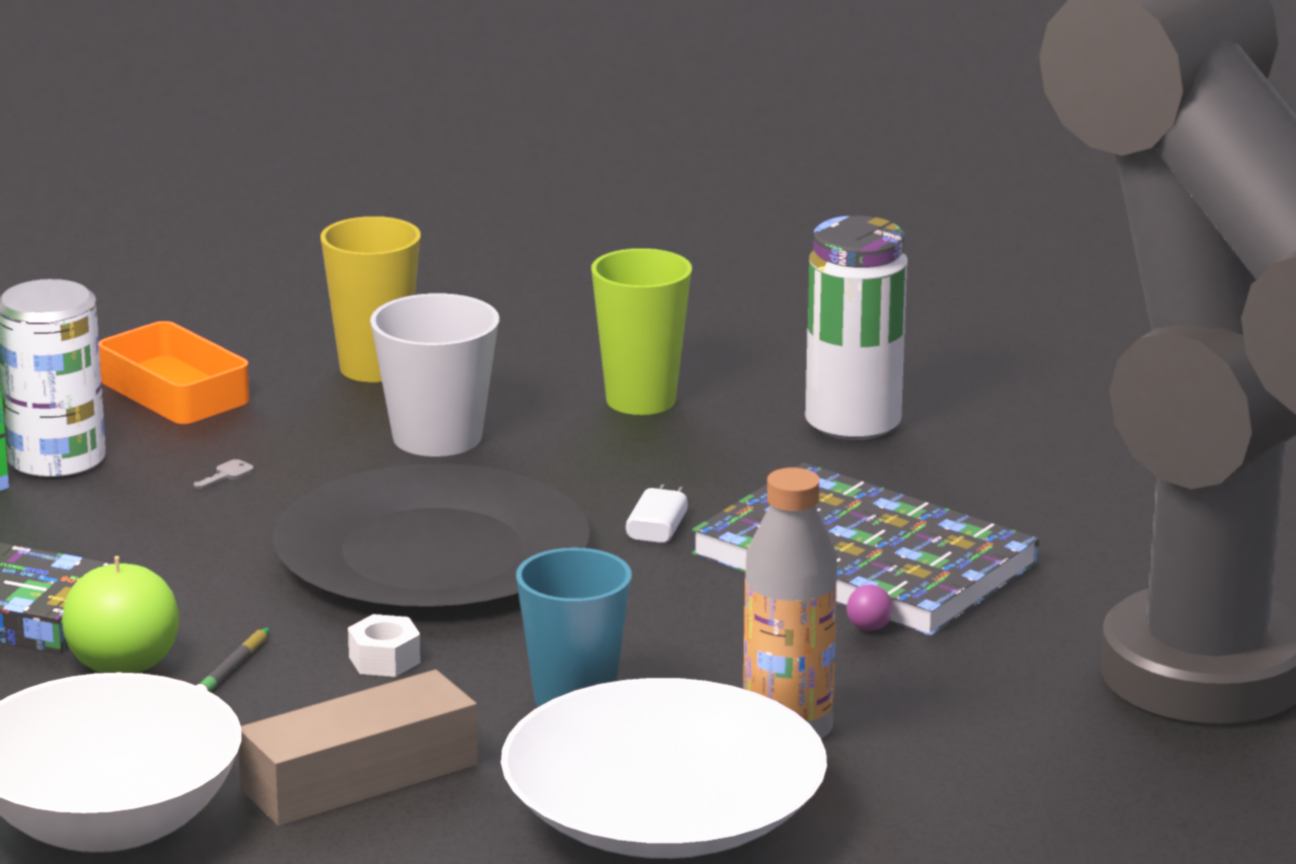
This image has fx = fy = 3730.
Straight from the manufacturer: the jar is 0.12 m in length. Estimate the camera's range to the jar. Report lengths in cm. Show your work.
Actual size ≈ 12.0 cm, as given
Edges: (853, 439), (859, 216)
Size in pixels = √((859 − 853)² + (439 − 216)²) = 223 px
Depth = focal length × actual size ÷ size in pixels = 3730 × 12.0 ÷ 223 = 200.7 cm
